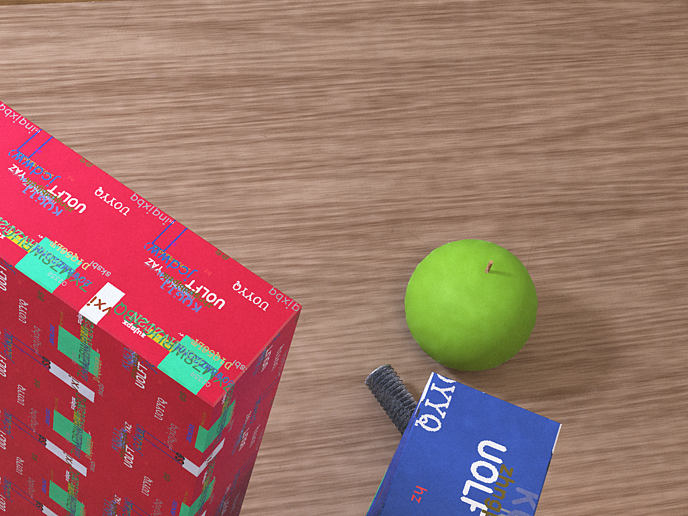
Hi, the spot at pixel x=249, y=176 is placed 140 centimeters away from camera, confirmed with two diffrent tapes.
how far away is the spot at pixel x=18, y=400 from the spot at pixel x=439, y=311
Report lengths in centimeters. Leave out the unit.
46.7

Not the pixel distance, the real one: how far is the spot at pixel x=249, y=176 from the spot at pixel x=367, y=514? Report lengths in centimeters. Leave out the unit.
42.8

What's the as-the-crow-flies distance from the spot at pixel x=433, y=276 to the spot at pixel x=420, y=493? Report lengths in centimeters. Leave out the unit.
40

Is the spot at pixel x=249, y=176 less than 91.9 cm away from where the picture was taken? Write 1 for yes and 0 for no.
0

